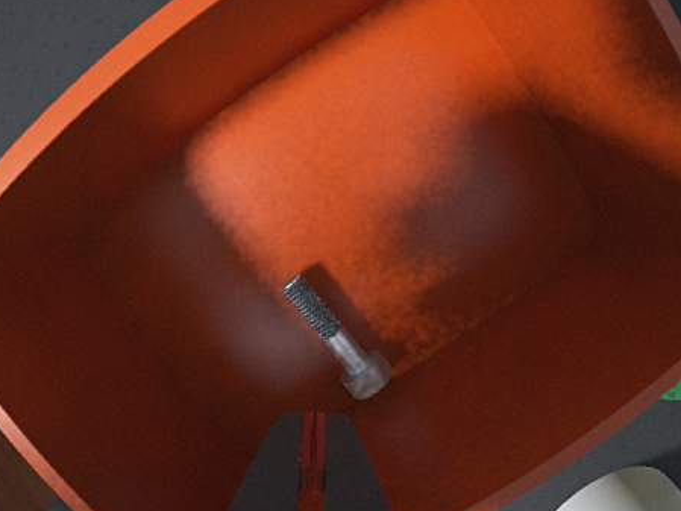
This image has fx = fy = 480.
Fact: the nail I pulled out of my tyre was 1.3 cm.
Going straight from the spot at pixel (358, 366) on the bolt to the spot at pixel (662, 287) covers 9 cm.
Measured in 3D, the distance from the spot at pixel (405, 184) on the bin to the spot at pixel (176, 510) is 11.3 cm.
